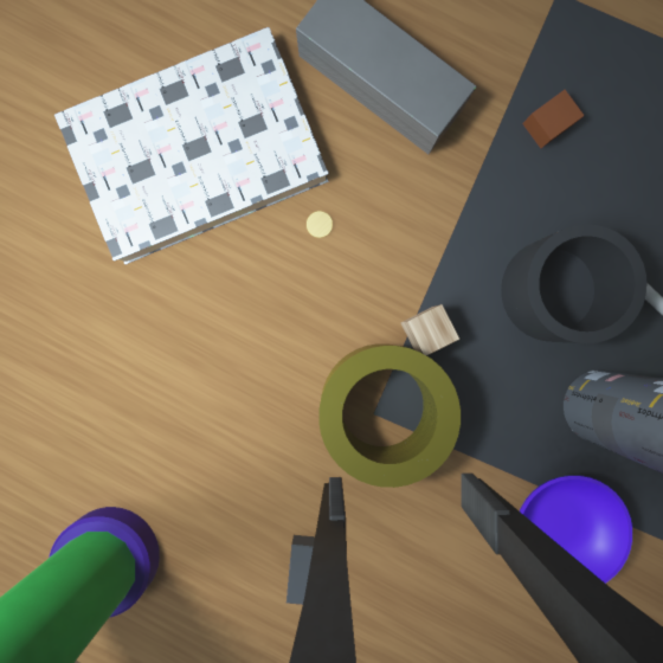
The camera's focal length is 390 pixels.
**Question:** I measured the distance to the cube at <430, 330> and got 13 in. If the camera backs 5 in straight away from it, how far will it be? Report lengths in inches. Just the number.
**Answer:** 18

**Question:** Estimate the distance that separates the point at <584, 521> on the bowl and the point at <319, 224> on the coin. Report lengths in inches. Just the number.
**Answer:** 14.5

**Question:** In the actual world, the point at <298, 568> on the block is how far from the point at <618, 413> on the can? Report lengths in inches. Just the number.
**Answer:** 11.5

